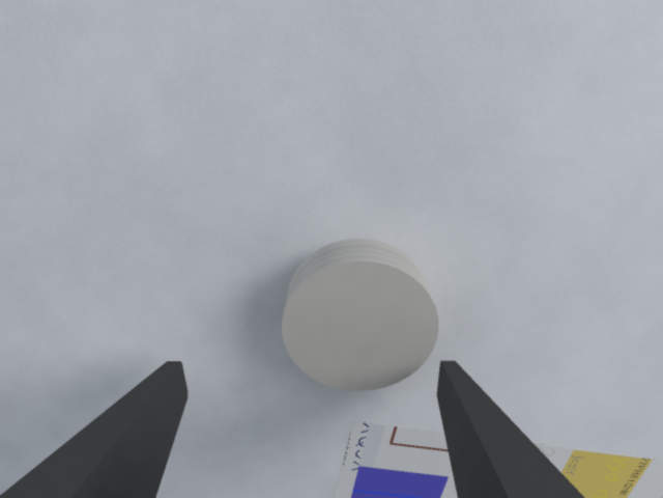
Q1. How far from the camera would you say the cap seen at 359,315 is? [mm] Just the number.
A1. 119

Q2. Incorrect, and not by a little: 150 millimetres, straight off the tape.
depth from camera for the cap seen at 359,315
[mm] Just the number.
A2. 150

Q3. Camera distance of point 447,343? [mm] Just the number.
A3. 178

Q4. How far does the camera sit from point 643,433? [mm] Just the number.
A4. 197

